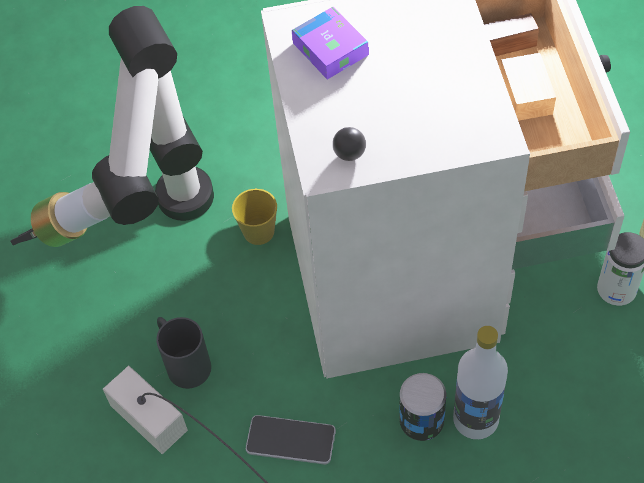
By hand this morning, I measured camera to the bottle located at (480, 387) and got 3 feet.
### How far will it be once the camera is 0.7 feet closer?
2.3 feet

